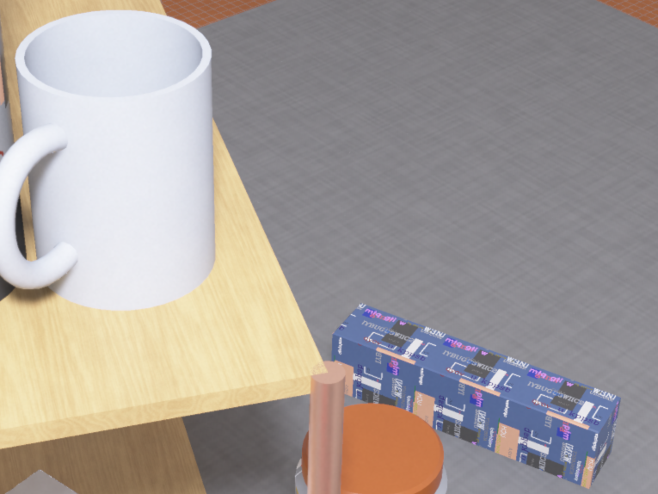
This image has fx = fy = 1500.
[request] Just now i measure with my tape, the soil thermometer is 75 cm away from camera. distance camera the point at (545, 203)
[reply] 112.9 cm
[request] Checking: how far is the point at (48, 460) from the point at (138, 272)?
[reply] 36.2 cm
